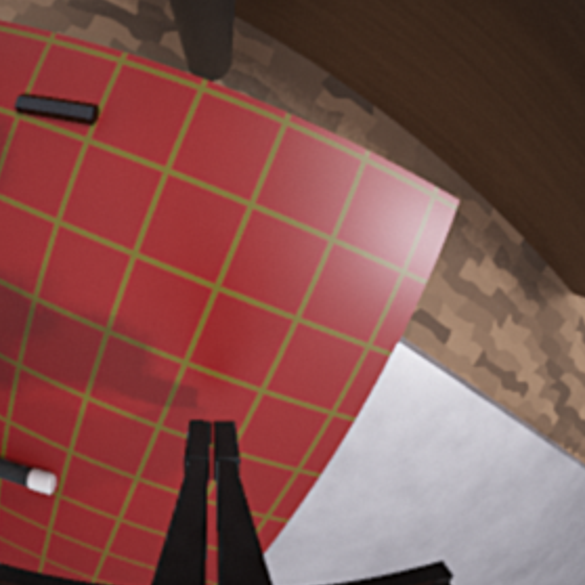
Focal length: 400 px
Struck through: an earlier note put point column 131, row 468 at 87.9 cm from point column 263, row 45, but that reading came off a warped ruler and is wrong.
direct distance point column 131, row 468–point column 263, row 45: 78 cm
